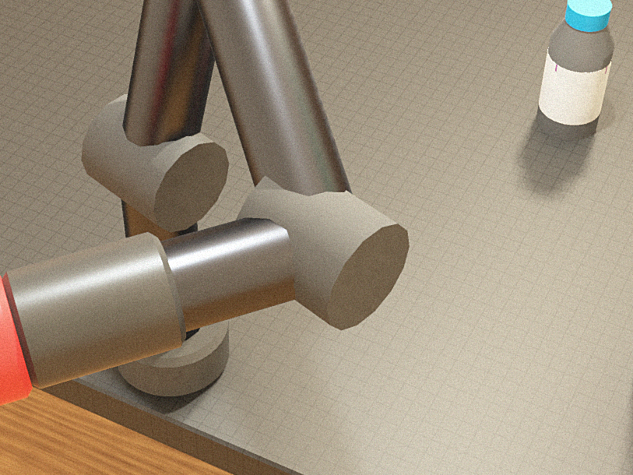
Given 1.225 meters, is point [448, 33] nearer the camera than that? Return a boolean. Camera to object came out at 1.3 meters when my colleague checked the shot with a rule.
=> false
